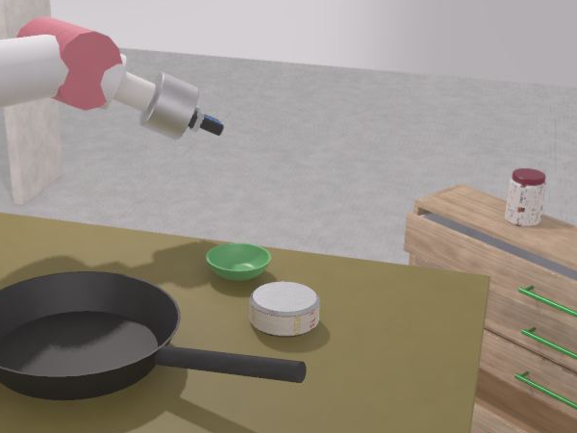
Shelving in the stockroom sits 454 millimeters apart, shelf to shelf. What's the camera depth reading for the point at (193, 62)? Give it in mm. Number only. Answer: 5706
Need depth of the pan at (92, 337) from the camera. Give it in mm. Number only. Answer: 1139
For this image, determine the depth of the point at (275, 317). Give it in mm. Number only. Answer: 1146
